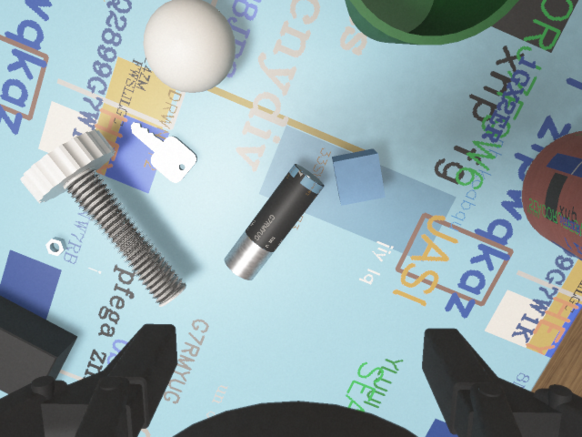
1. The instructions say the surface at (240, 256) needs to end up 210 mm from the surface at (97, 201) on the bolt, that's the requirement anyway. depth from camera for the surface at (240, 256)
285 mm.
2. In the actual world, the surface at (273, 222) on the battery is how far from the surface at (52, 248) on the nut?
140 mm.
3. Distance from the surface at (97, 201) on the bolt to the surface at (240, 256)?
82 mm.
